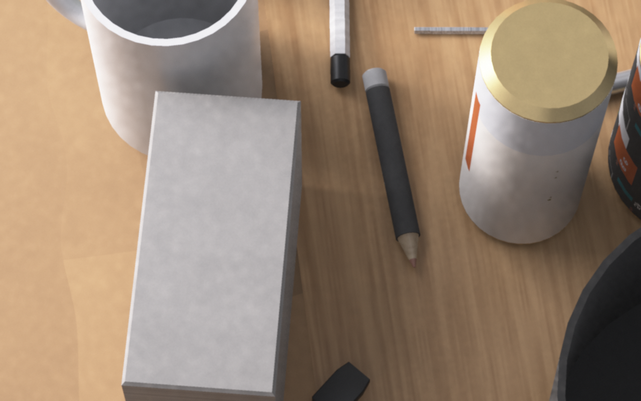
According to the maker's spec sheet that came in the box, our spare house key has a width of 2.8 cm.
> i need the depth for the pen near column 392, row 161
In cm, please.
95
